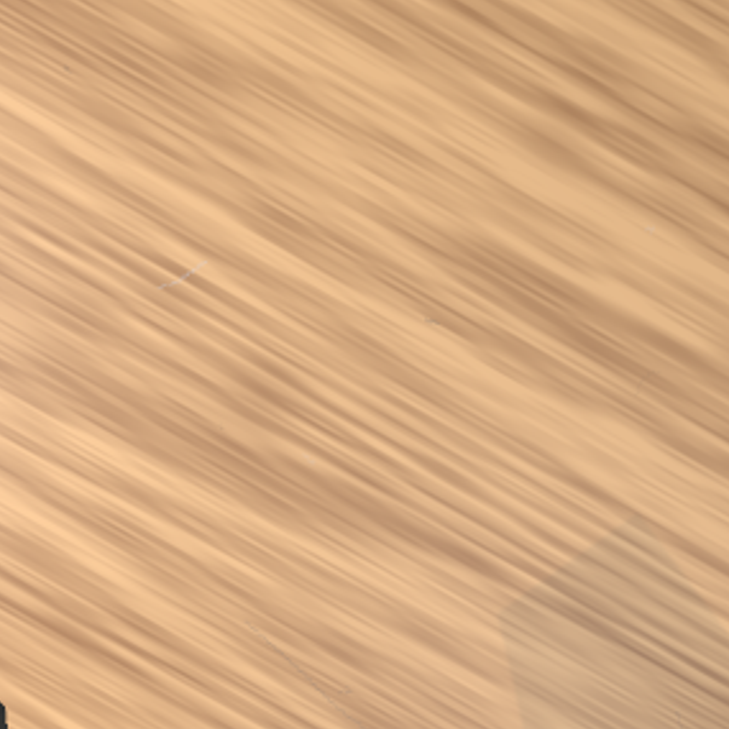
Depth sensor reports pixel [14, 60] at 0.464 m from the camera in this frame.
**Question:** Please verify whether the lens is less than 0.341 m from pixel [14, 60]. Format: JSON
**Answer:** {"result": false}

